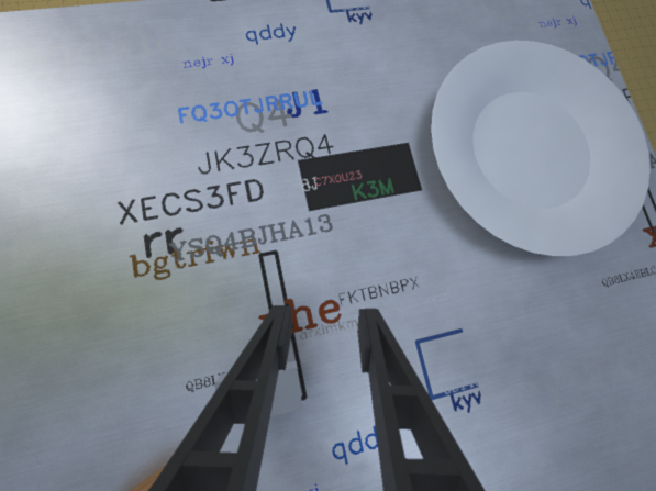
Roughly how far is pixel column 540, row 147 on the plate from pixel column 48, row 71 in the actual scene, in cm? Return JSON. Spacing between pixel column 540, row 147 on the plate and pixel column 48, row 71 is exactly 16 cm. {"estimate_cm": 16}
